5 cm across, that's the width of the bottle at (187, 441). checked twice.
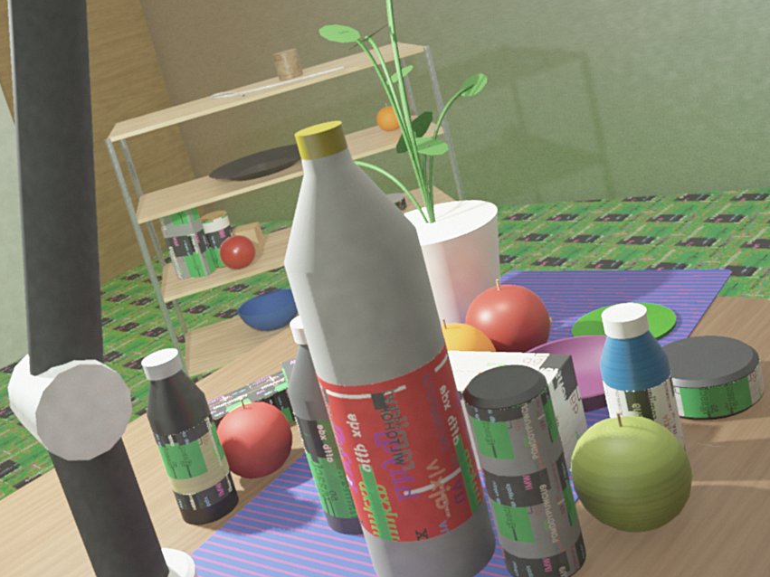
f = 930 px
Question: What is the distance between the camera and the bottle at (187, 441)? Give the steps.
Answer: Real size ≈ 5.0 cm, as given
Edge pixels: (157, 446), (215, 427)
Size in pixels = √((215 - 157)² + (446 - 427)²) = 61 px
Depth = focal length × real size / size in pixels = 930 × 5.0 / 61 = 76.2 cm
